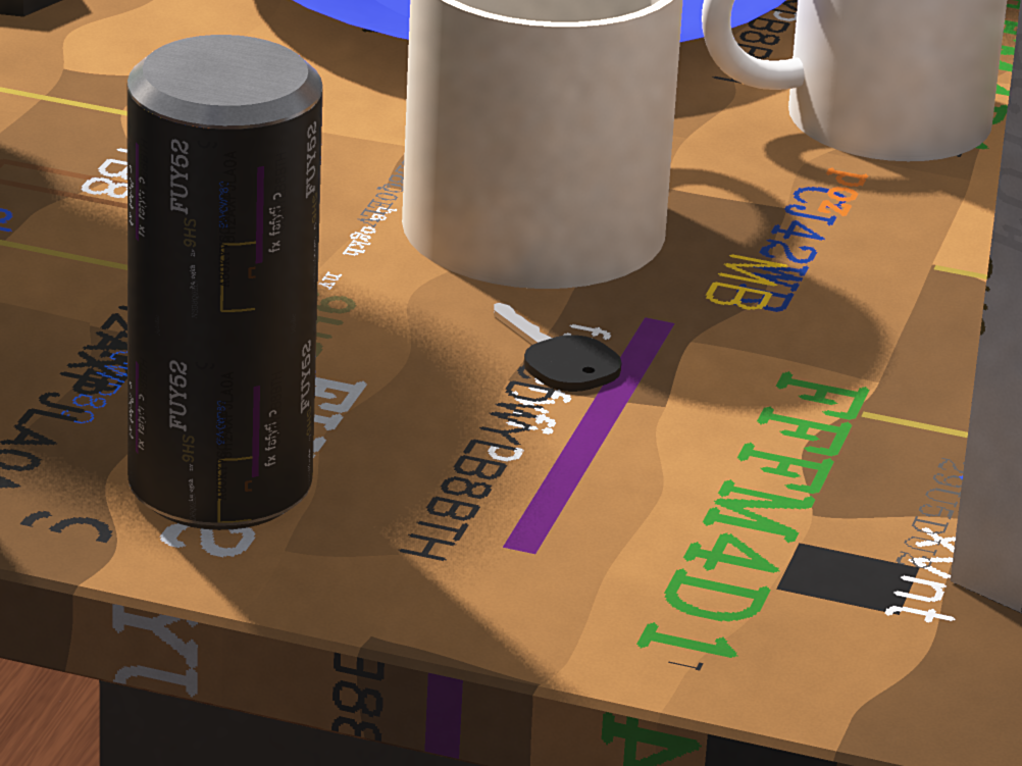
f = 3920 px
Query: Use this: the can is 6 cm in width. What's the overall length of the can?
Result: around 16.1 cm
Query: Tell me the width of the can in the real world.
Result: 6 cm
